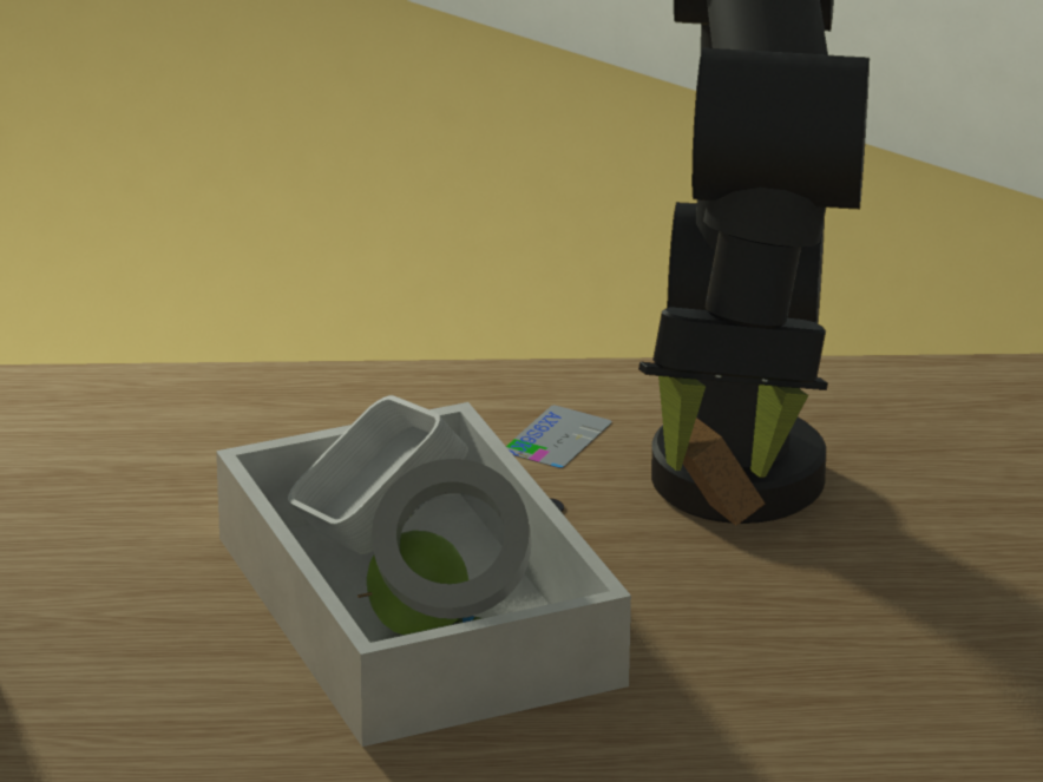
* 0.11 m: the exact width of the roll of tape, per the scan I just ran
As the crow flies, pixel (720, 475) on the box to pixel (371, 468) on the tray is 0.37 m.
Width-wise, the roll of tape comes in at 0.11 m.
